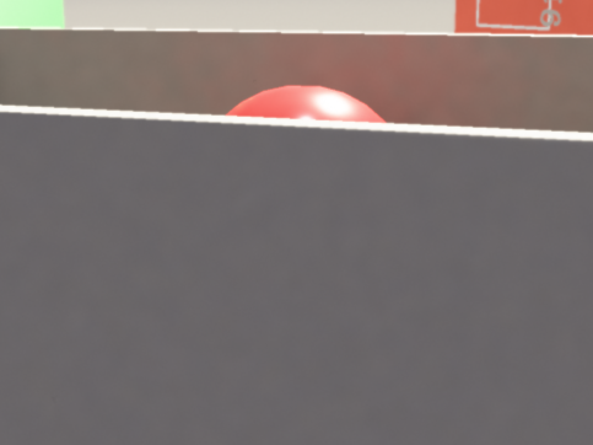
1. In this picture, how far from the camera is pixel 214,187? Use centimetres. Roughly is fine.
That's 15 centimetres.
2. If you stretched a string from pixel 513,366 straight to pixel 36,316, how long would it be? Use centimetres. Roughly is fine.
My estimate is 8 centimetres.
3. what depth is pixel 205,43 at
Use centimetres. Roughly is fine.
The camera is 36 centimetres from pixel 205,43.
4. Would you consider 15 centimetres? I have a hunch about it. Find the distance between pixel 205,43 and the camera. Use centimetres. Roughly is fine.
Approximately 36 centimetres.
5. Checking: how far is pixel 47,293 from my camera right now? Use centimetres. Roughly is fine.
Estimated at 17 centimetres.
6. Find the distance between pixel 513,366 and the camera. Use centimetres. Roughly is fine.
14 centimetres or so.
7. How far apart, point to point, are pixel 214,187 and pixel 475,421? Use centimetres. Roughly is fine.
The distance is about 5 centimetres.
